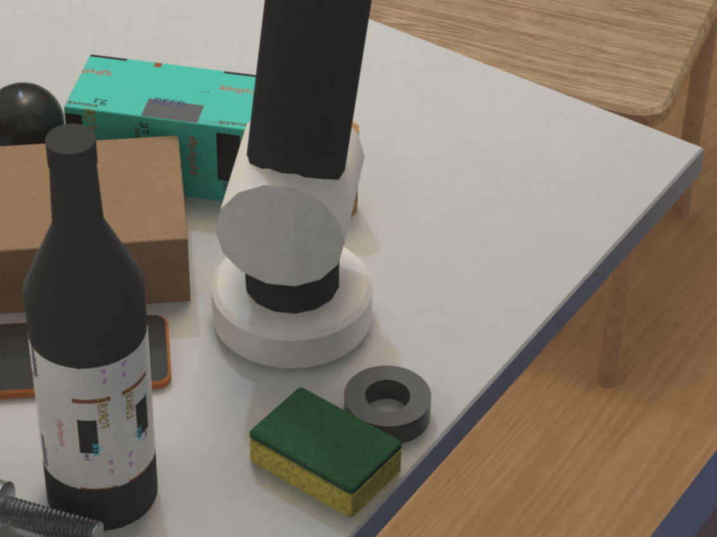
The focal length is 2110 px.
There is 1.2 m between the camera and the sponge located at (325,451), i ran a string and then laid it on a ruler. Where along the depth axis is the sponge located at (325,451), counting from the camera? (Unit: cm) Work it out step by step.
Depth: about 120.0 cm (as stated)
No estimate is needed, so the answer is 120.0 cm.
